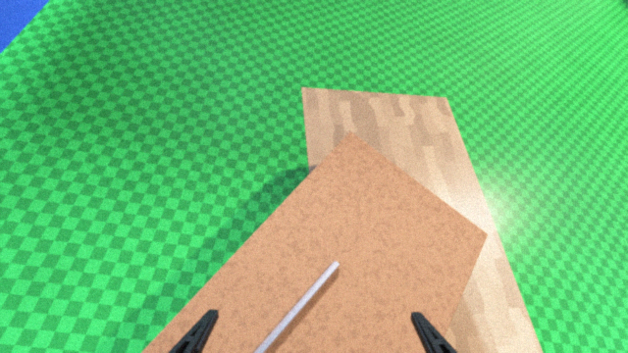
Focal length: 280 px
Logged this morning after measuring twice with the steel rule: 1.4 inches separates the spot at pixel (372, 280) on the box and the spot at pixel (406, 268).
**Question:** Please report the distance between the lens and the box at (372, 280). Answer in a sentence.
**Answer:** The box at (372, 280) sits 9.3 inches from the camera.

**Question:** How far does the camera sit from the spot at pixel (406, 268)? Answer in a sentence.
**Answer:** The spot at pixel (406, 268) has a depth from the camera of 9.8 inches.

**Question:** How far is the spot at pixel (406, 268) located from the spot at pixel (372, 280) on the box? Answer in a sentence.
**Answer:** As the crow flies, the spot at pixel (372, 280) on the box to the spot at pixel (406, 268) is 1.4 inches.

